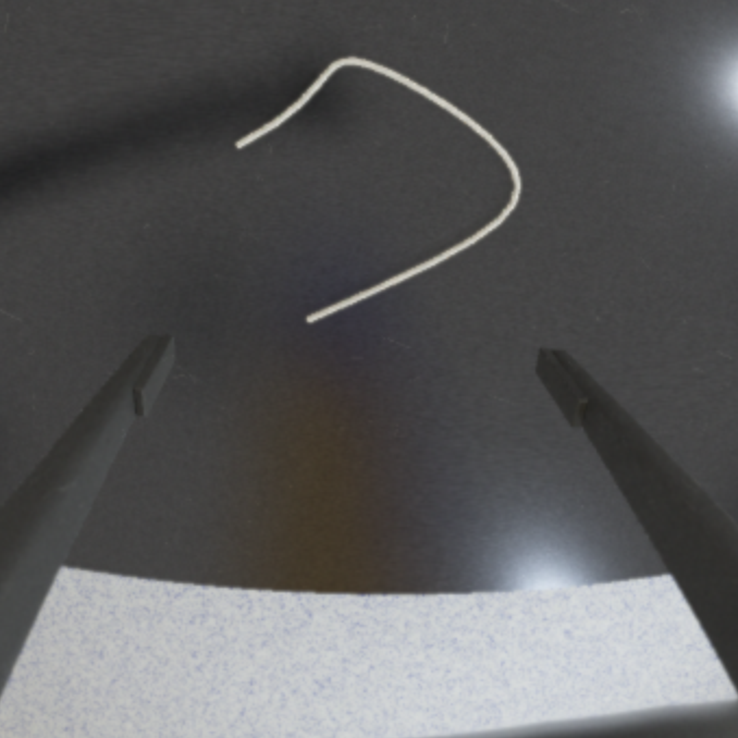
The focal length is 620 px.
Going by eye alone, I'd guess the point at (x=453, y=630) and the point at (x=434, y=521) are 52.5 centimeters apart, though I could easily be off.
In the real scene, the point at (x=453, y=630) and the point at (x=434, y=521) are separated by 151.7 centimeters, point to point.
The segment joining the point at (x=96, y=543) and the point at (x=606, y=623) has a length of 194.4 centimeters.
